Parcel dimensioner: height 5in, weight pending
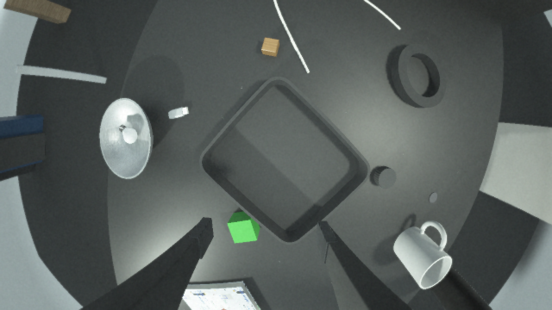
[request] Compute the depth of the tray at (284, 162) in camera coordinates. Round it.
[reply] Around 12in
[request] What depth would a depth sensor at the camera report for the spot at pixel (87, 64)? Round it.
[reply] Around 38in
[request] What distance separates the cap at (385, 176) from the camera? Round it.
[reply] Around 11in
